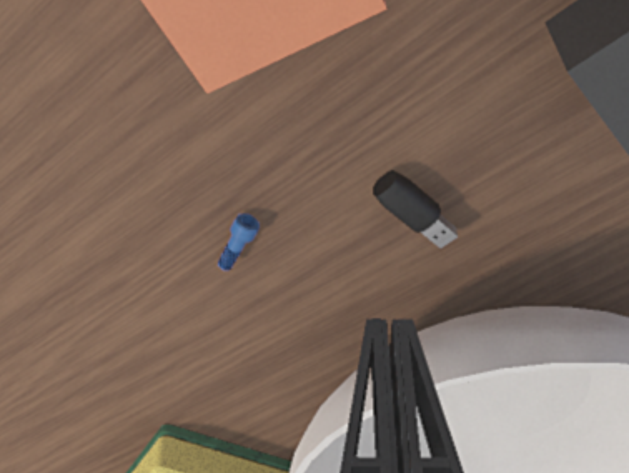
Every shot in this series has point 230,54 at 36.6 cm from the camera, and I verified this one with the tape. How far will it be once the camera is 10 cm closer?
Going by the figure you gave, it's 26.6 cm.
